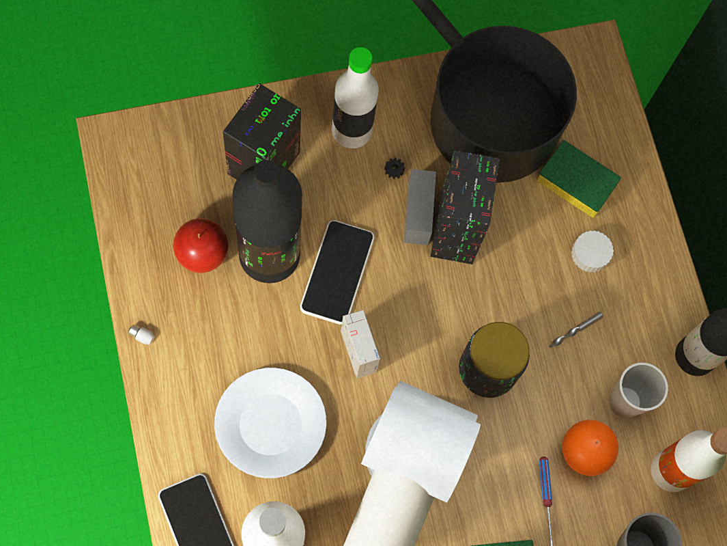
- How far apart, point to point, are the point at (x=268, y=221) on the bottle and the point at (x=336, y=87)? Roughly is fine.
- 0.3 m.
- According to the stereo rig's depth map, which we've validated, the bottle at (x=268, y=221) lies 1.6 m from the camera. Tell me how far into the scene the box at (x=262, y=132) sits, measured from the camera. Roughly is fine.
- 1.7 m.
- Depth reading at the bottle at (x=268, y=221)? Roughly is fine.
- 1.6 m.
